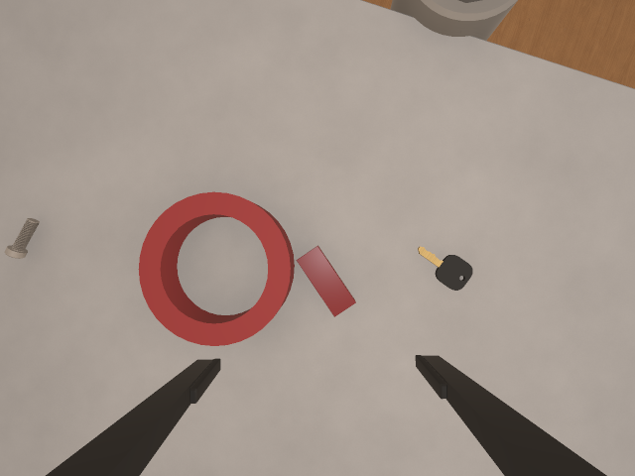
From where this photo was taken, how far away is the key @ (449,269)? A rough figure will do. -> The key @ (449,269) is at a depth of 0.23 meters.
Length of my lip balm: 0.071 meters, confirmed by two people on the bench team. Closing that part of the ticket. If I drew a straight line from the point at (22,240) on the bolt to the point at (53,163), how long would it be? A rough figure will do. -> From the point at (22,240) on the bolt to the point at (53,163) it is 0.06 meters.
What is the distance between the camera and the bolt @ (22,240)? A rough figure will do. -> In camera coordinates, the bolt @ (22,240) has a depth of 0.24 meters.
